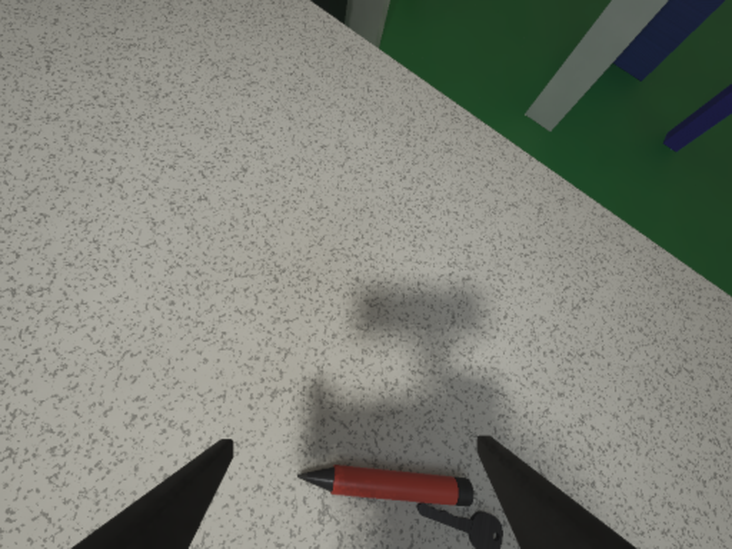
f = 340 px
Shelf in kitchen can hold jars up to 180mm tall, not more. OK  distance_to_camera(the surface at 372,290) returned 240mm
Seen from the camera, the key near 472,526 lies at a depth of 192mm.
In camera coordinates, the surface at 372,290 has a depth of 240mm.
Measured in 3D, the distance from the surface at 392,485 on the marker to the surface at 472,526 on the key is 55mm.
